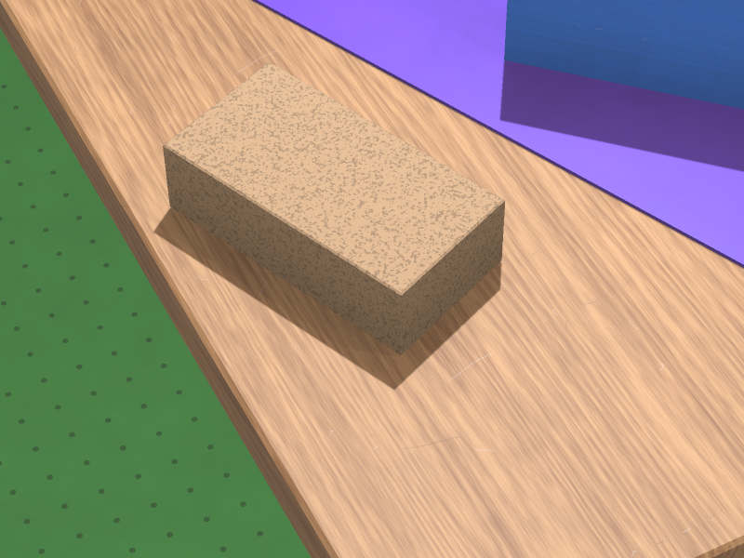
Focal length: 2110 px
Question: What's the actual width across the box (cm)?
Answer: 7.3 cm.

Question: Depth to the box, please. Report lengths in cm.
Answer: 82.6 cm.

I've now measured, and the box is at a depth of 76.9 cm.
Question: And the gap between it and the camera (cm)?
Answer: 76.9 cm.

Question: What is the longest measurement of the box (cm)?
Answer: 12.2 cm.

